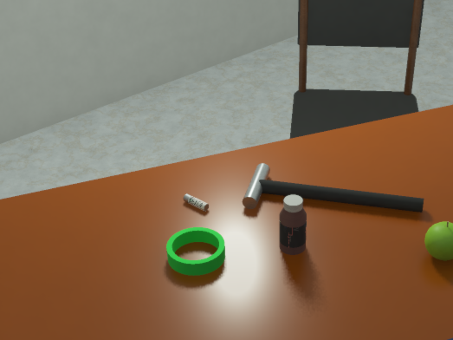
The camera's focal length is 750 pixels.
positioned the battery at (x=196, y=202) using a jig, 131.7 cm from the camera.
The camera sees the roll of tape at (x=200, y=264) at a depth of 116.7 cm.
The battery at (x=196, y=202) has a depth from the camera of 131.7 cm.
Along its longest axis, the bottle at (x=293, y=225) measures 10 cm.
